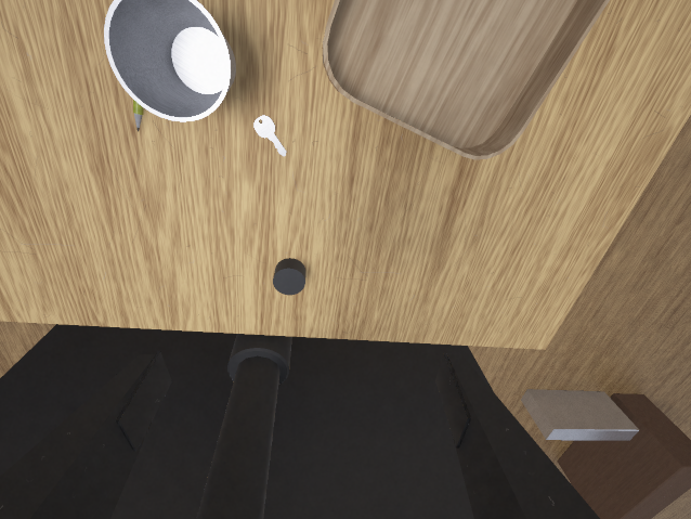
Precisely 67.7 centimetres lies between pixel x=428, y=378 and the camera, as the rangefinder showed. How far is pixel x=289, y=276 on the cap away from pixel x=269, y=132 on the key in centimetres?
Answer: 16.3 cm
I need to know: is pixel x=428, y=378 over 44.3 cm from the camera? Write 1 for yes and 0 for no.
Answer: 1
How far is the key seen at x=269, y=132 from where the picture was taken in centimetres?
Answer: 32.7 cm from the camera.
